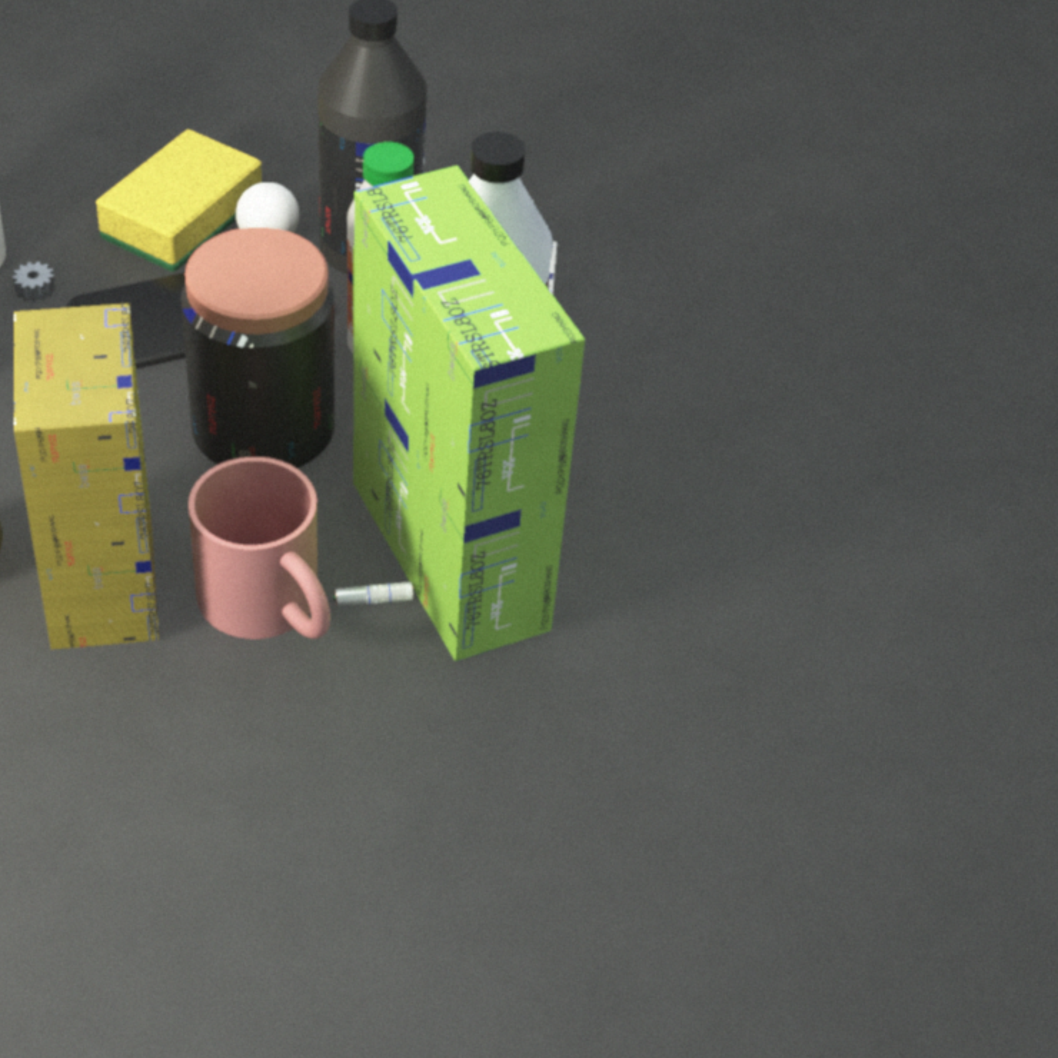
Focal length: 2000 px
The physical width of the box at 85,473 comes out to 0.062 m.
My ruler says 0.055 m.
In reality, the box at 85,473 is 0.055 m wide.
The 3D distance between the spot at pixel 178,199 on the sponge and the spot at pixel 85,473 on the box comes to 0.336 m.
